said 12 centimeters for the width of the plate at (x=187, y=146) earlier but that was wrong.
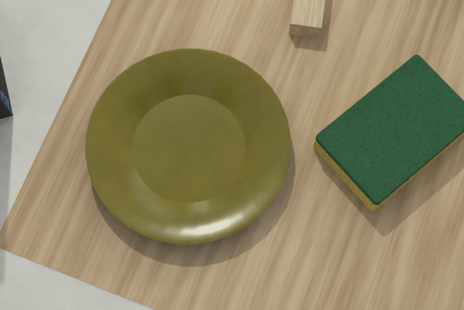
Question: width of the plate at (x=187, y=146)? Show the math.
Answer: Distance ≈ 62.0 cm
Endpoints: (85, 146), (290, 146)
Apparent size = 290 - 85 = 205 px
Focal length ≈ 810 px
True size = distance * apparent size / focal length = 62.0 * 205 / 810 = 15.7 cm
